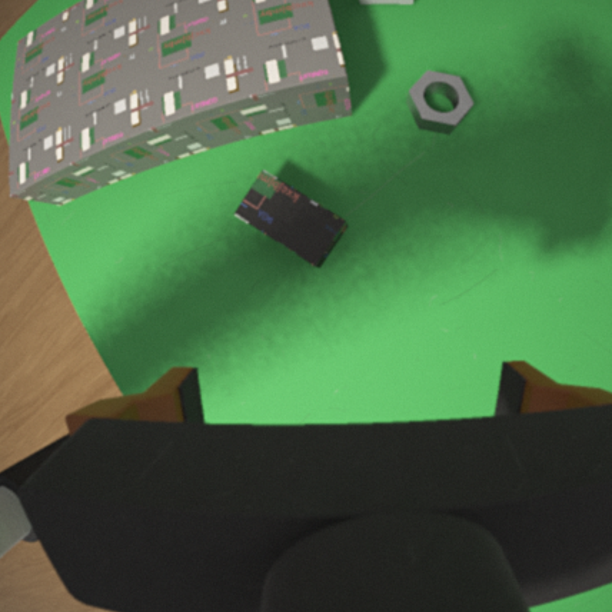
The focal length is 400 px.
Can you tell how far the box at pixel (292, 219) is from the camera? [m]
0.246 m
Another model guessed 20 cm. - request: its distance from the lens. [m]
0.246 m
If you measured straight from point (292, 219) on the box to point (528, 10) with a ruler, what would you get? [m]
0.269 m
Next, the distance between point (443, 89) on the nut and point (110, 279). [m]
0.29 m
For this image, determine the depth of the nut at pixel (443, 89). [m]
0.241 m
